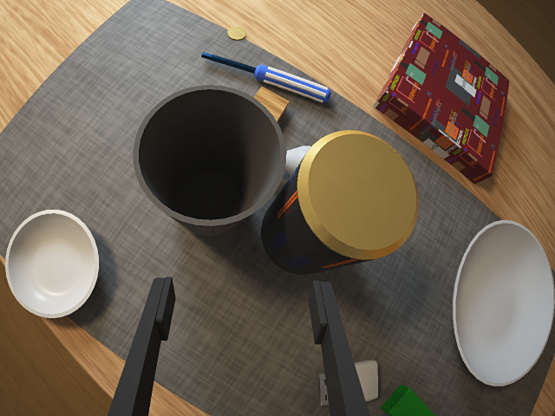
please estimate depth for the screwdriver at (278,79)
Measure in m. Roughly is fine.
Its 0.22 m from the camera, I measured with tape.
0.22 m
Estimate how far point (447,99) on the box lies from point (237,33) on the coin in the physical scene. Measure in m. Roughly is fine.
0.17 m
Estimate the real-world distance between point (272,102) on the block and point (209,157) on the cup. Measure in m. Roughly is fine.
0.06 m
